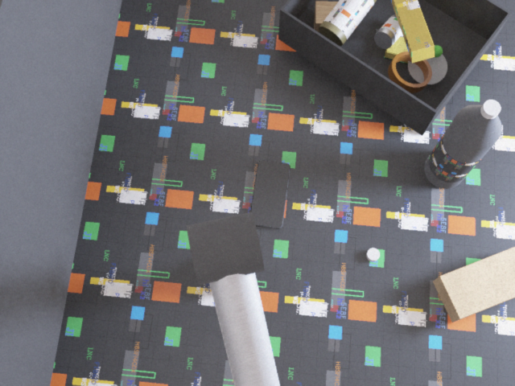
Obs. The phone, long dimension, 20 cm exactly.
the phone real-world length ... 20 cm
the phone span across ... 9 cm
